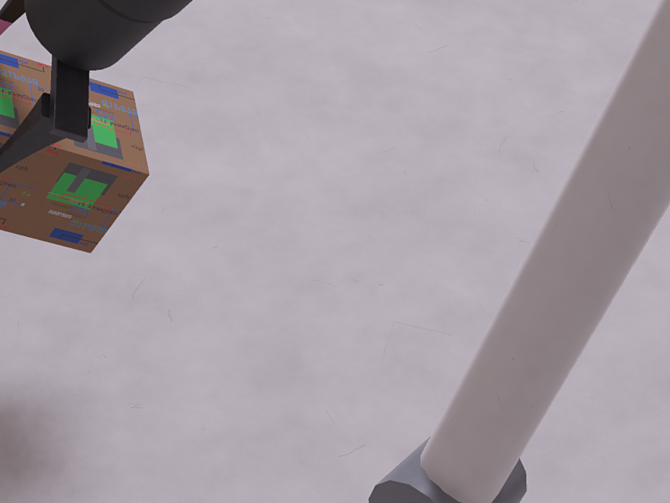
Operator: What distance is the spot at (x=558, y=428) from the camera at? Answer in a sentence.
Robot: The range from the camera to the spot at (x=558, y=428) is 129.1 cm.
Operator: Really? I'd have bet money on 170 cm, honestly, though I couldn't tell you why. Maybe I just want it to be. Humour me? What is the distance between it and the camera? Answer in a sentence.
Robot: Relative to the camera, the spot at (x=558, y=428) sits at a depth of 129.1 cm.
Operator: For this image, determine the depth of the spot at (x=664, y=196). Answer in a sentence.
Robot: Measured from the camera, the spot at (x=664, y=196) is 79.9 cm away.
